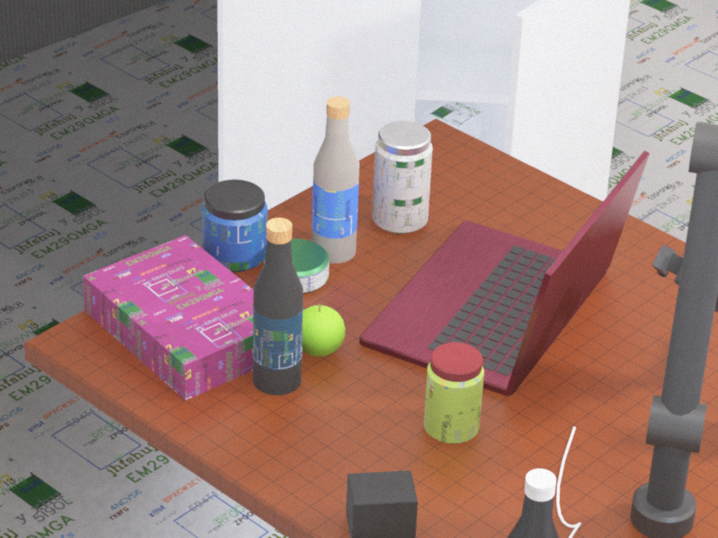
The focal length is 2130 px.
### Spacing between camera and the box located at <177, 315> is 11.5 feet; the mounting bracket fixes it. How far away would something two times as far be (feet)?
23 feet

